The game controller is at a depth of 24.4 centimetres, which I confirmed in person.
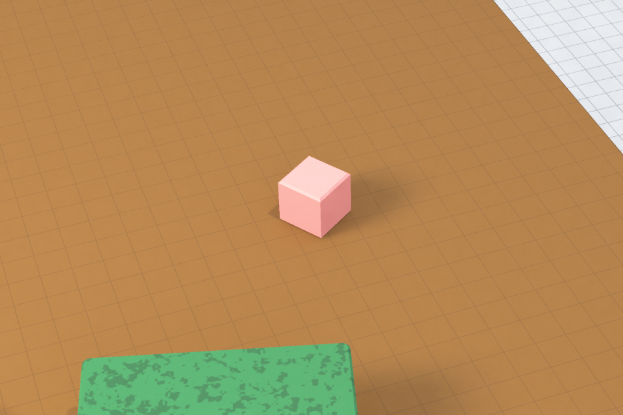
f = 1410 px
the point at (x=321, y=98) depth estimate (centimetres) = 73.4
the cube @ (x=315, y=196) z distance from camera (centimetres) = 63.8
